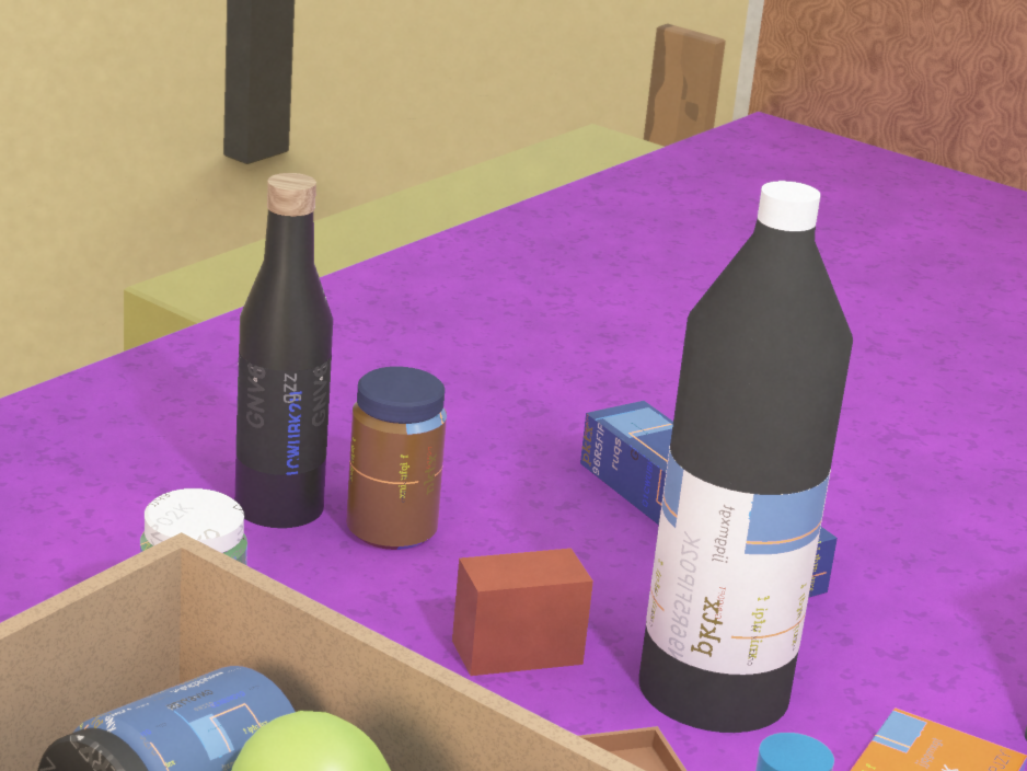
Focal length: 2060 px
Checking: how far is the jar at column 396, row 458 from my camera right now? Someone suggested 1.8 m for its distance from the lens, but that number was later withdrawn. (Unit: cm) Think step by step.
True size ≈ 5.9 cm
Opposite edges: (351, 454), (442, 461)
Size in pixels = √((442 − 351)² + (461 − 454)²) = 91 px
Distance = focal length × true size / size in pixels = 2060 × 5.9 / 91 = 133.6 cm
